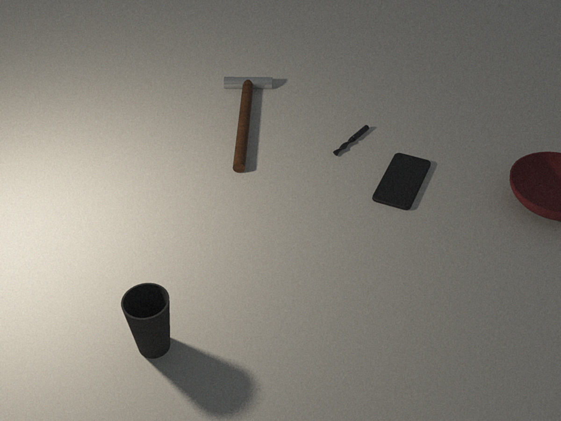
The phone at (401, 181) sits 1.426 metres from the camera.
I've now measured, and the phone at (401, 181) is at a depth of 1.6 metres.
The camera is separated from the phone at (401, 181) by 1.6 metres.
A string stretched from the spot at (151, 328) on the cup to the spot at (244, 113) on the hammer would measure 0.714 metres.
